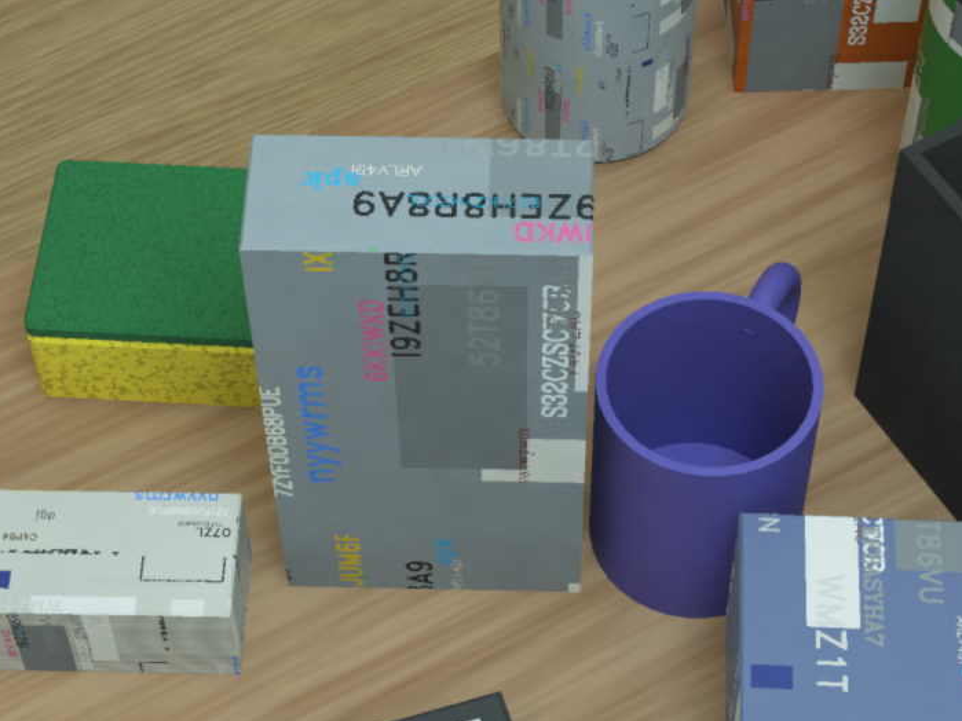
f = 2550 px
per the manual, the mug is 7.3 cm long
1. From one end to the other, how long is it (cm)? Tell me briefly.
The span of the mug along its longest direction is 7.3 cm.
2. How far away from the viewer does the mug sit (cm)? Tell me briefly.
The z-distance from the camera to the mug is 58.5 cm.
